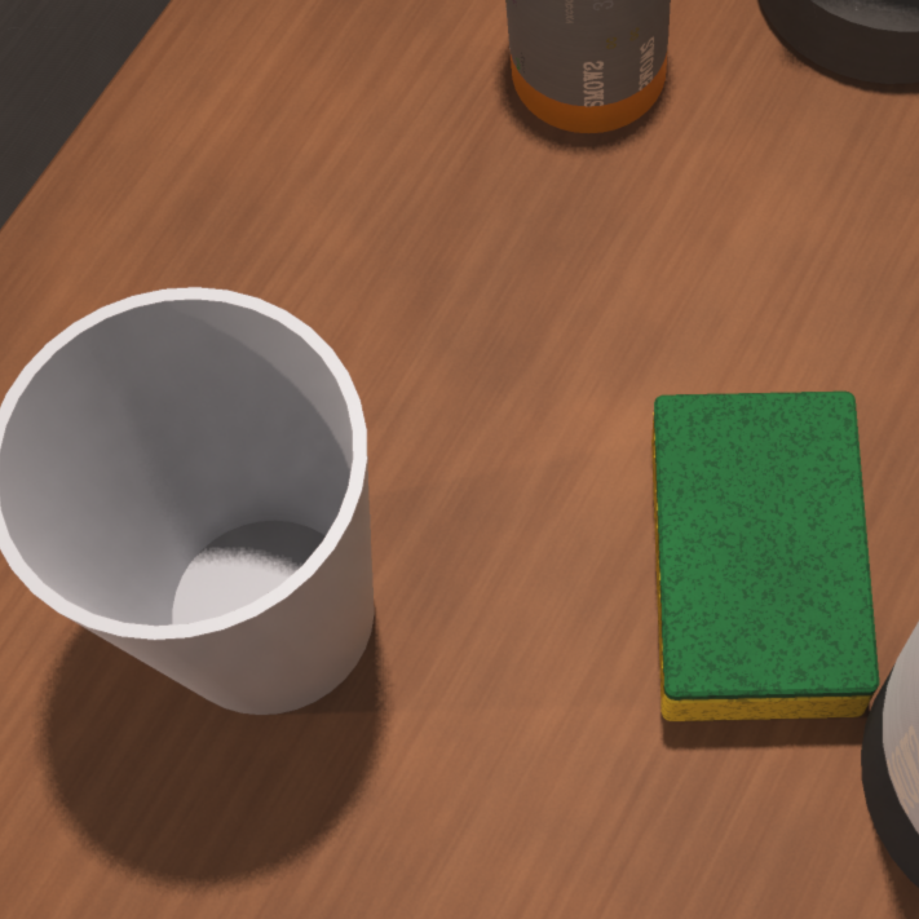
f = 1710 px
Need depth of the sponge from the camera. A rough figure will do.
The sponge sits about 46 cm away.
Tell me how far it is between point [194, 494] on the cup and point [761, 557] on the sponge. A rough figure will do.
Just about 16 cm.
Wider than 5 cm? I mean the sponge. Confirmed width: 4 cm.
no
